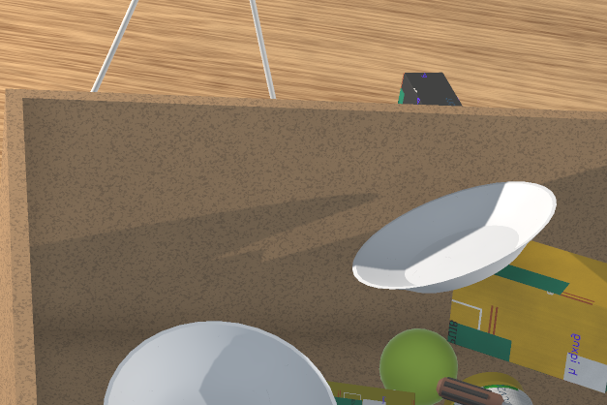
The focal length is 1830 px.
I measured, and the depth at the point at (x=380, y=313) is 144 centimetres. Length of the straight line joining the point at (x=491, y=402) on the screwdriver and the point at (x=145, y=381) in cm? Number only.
23
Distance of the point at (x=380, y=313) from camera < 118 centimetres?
No
